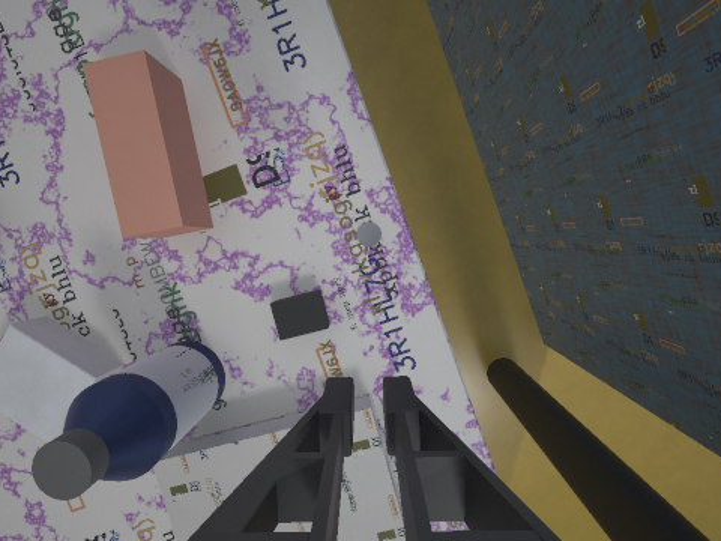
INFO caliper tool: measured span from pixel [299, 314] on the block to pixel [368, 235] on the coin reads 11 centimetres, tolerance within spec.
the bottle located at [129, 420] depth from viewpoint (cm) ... 30.5
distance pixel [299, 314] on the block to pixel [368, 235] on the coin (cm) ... 11
